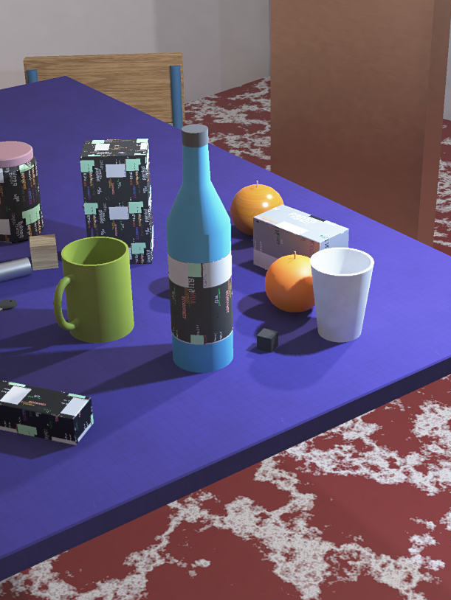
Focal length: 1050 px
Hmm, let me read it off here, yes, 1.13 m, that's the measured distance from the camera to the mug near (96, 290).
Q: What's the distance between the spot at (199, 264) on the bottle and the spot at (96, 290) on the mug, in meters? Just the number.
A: 0.15
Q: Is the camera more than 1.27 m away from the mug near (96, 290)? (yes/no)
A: No.
